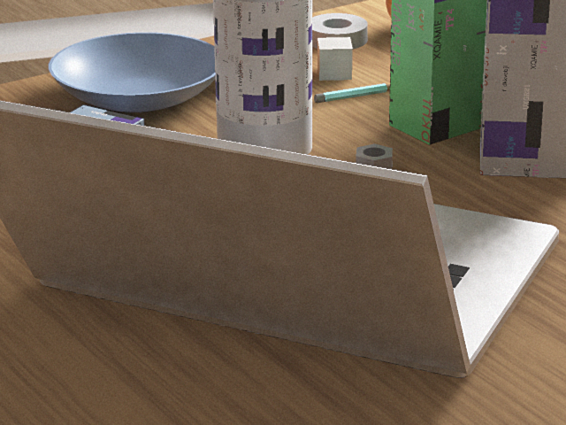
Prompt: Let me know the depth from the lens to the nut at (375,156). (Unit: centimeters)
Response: 149.4

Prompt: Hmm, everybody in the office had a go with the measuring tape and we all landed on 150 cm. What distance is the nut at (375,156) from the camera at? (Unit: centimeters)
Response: 150

